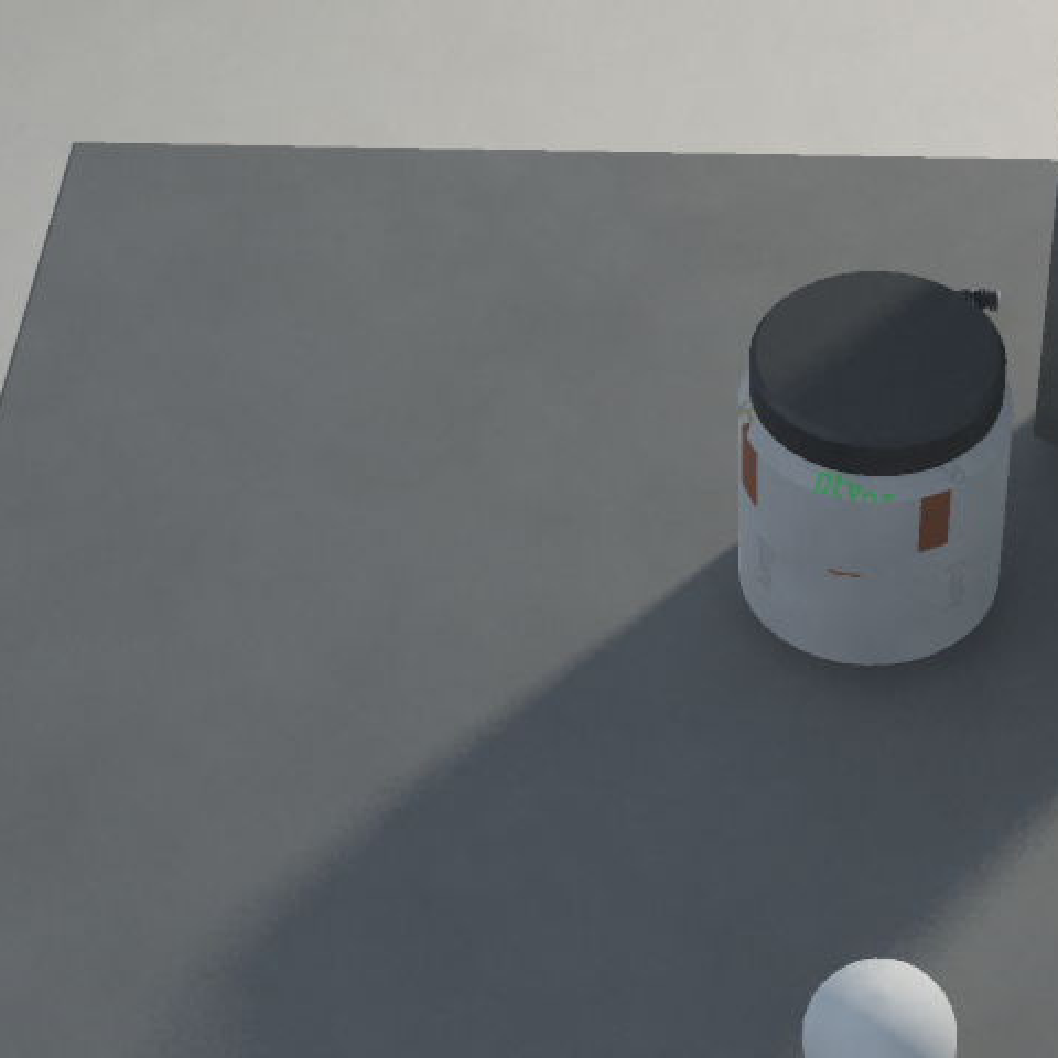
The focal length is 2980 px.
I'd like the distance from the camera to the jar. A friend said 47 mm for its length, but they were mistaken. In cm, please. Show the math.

Actual size ≈ 11.4 cm
Opposite edges: (876, 272), (876, 664)
Apparent size = 664 − 272 = 392 px
Depth = focal length × actual size / apparent size = 2980 × 11.4 / 392 = 86.7 cm
